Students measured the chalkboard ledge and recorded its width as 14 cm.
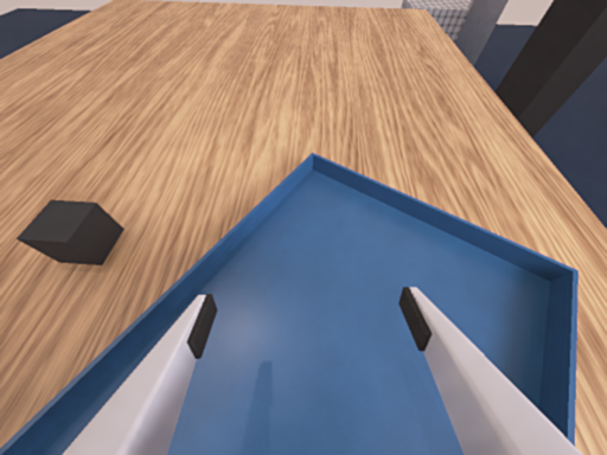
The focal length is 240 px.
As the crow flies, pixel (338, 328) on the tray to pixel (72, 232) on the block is 18 cm.
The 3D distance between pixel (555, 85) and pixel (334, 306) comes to 139 cm.
